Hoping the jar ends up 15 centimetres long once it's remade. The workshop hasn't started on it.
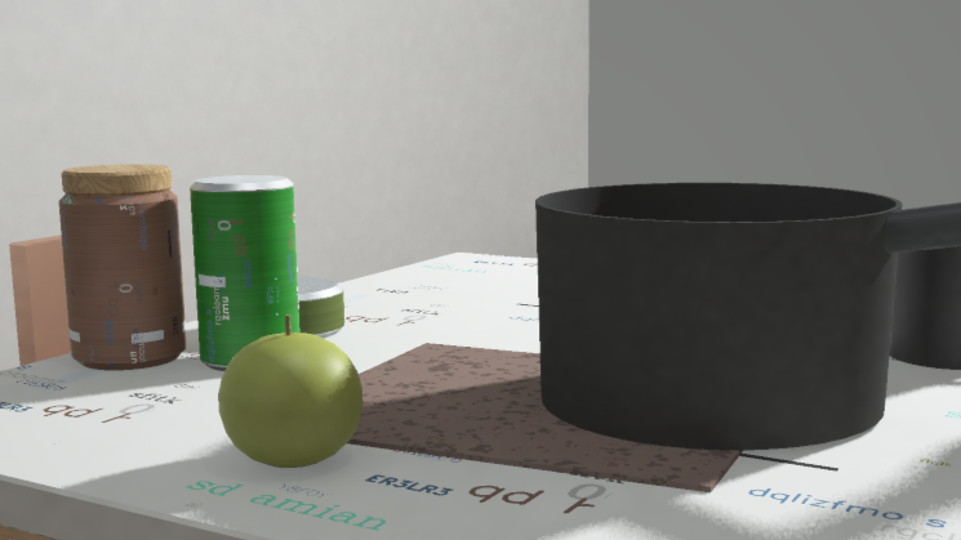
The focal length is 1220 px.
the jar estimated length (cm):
13
